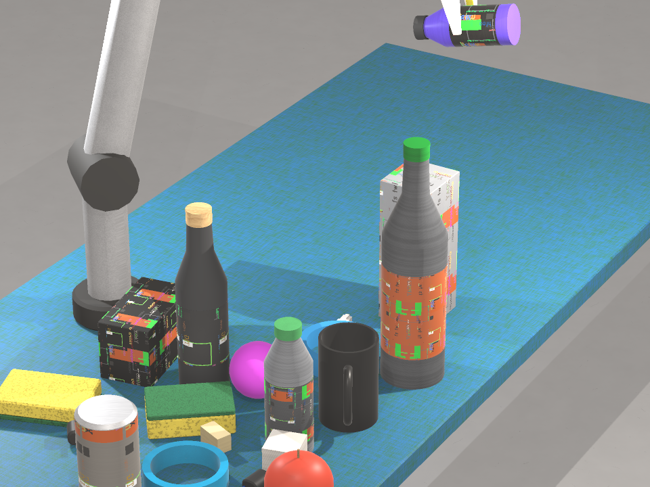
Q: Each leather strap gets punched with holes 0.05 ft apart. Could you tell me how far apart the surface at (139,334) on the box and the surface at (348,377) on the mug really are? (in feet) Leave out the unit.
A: 0.9
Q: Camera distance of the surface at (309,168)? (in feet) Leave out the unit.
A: 9.8
